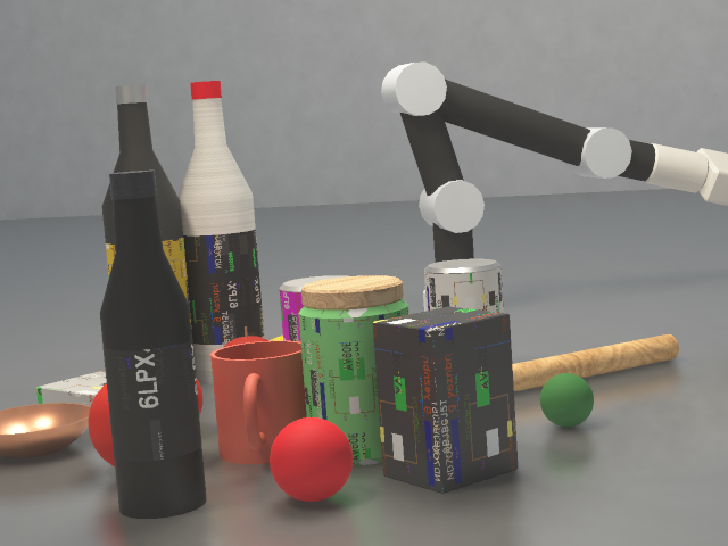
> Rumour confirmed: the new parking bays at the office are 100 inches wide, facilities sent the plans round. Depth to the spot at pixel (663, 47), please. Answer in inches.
The camera is 130.1 inches from the spot at pixel (663, 47).
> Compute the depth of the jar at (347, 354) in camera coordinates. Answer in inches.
Around 36 inches.
